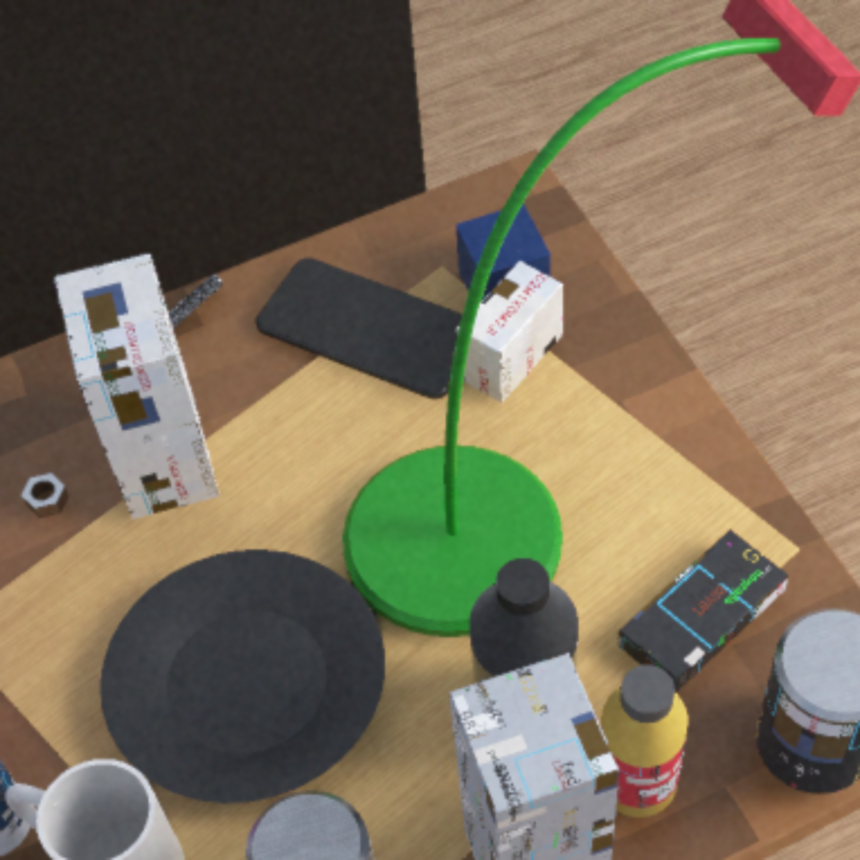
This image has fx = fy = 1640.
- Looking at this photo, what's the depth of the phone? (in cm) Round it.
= 121
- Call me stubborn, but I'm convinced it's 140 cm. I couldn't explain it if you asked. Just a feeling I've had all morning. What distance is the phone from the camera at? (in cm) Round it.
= 121
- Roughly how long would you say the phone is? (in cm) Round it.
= 15
